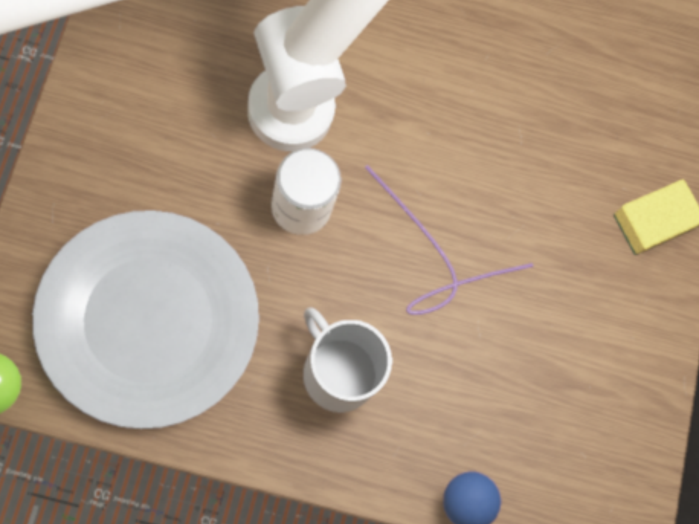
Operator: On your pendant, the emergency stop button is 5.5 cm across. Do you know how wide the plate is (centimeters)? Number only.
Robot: 25.6
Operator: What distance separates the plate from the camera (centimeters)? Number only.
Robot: 124.9
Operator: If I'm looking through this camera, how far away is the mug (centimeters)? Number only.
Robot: 126.7
